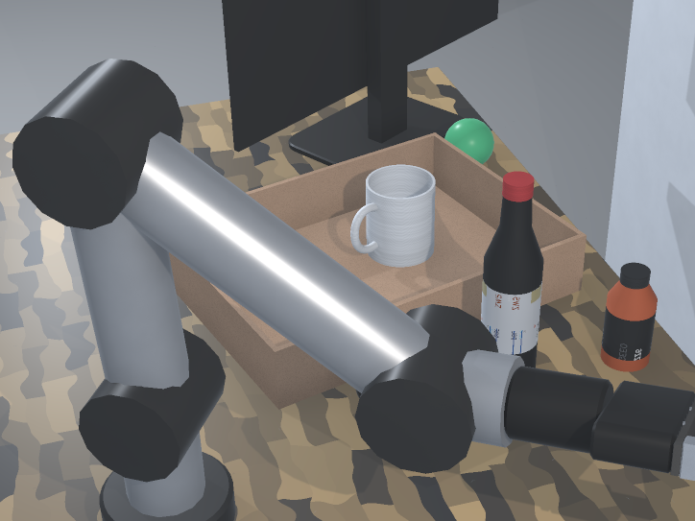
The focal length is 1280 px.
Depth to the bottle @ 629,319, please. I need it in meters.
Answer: 1.32 m
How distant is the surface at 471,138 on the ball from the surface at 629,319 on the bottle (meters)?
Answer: 0.45 m
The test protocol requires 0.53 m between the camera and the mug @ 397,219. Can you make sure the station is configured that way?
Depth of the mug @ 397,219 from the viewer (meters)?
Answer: 1.49 m
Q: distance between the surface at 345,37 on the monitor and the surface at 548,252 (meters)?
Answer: 0.44 m
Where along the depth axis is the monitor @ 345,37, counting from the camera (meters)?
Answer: 1.68 m
